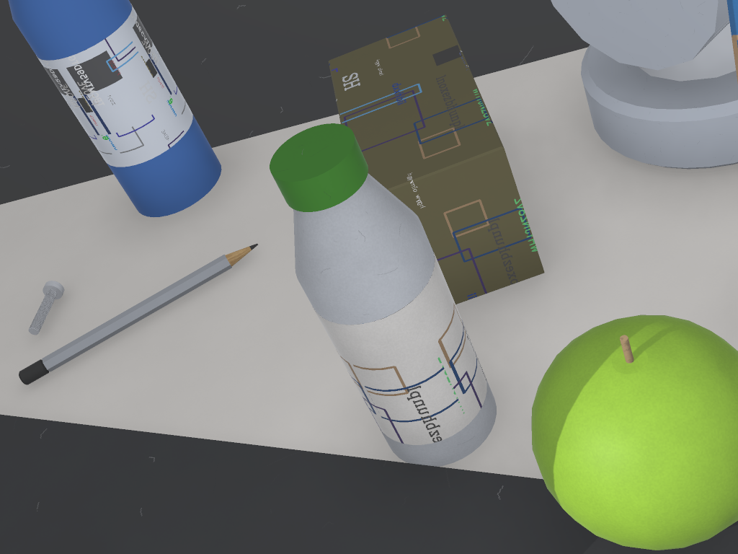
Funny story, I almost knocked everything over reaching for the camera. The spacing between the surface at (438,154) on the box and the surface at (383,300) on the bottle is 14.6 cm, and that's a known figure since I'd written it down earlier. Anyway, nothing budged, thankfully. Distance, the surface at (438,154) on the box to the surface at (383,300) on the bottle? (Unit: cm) 14.6 cm.
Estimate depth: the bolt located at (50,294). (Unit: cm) About 79.4 cm.
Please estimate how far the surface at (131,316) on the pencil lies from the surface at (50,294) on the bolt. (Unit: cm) About 9.8 cm.
